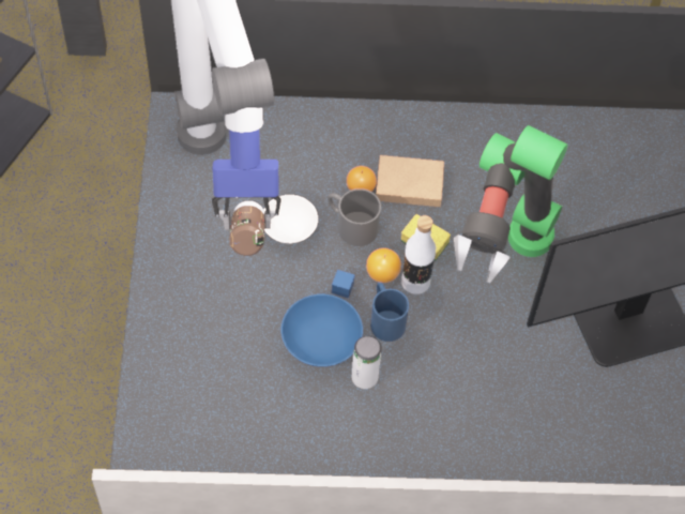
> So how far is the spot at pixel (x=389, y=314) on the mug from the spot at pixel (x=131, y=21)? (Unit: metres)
It comes to 1.63 m.
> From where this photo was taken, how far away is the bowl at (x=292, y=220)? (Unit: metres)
Approximately 3.01 m.
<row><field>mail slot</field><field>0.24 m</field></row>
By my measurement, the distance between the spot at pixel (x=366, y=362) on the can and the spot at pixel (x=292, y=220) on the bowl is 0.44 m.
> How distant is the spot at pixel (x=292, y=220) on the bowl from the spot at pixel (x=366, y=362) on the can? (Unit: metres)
I get 0.44 m.
